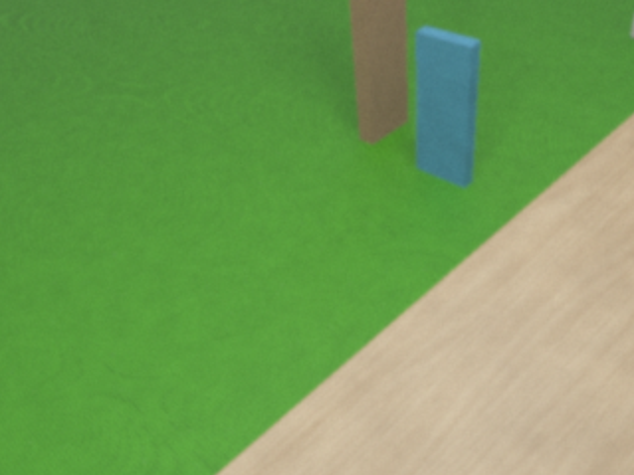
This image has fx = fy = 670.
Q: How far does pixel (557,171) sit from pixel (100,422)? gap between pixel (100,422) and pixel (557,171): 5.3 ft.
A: It's 5.3 ft.
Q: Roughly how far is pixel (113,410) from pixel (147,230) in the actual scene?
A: 2.4 ft
